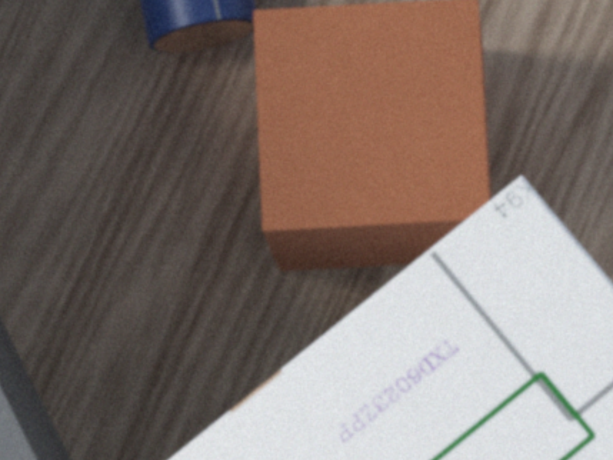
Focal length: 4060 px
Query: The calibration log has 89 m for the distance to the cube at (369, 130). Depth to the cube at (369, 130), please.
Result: About 89 cm, going by the photo. Is 89 m a typo?
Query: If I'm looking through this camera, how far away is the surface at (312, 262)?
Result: About 92.7 cm
